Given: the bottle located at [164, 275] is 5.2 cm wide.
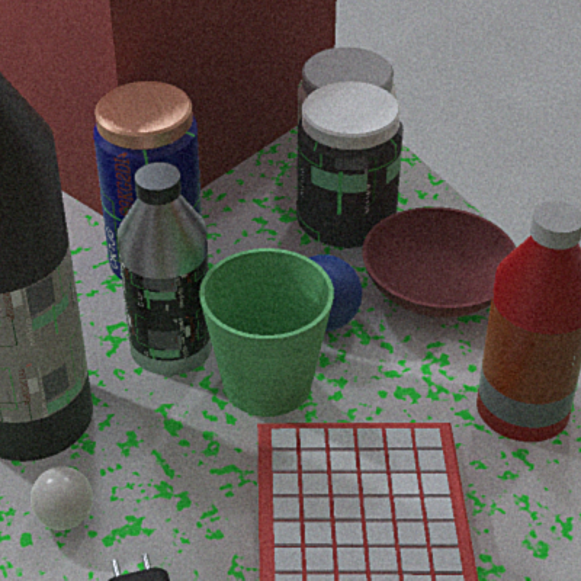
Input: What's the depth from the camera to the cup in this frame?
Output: 75.1 cm.
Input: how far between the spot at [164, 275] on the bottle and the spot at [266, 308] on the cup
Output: 7.9 cm.
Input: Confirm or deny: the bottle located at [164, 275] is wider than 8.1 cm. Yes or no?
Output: No.
